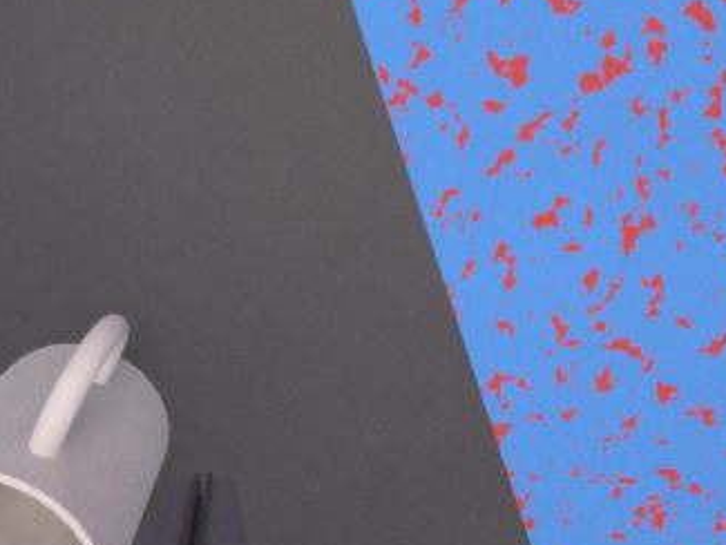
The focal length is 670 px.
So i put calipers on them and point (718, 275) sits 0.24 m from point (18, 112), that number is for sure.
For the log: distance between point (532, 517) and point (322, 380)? 0.101 m
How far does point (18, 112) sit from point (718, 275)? 0.24 m
